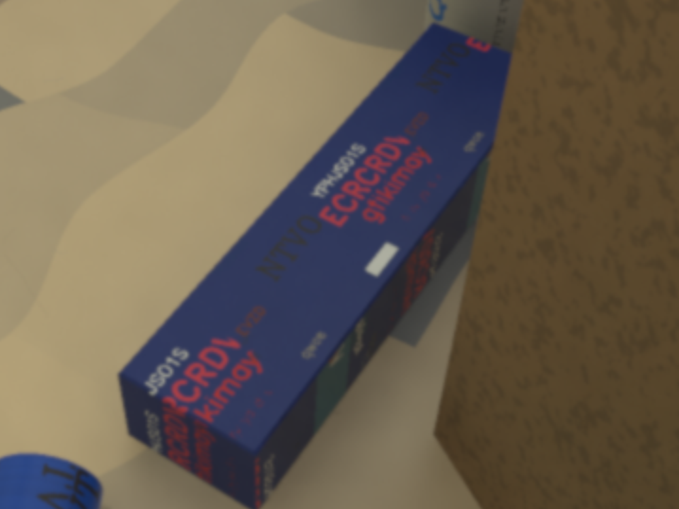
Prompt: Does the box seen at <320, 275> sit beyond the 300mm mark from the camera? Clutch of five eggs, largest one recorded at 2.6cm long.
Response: yes

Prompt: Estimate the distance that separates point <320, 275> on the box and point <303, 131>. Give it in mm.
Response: 103

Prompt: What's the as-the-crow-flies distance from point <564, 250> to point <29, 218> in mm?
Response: 222

